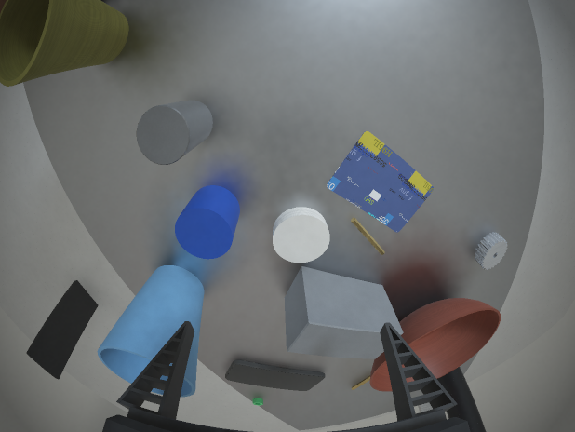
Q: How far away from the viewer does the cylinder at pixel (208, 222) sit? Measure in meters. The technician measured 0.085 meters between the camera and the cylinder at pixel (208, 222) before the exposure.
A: 0.085 meters
